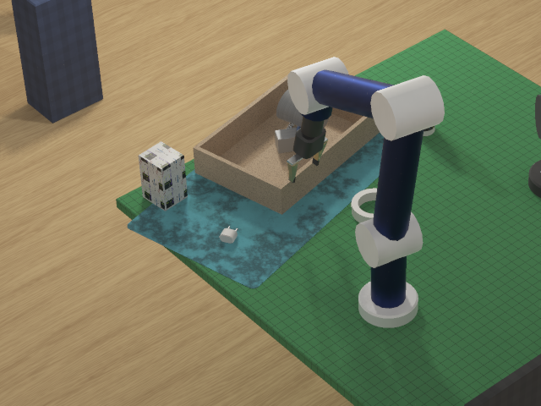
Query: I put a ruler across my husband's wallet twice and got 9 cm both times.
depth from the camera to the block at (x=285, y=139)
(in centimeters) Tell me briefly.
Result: 400 cm from the camera.
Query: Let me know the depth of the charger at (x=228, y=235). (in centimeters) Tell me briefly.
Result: Its depth is about 377 cm.
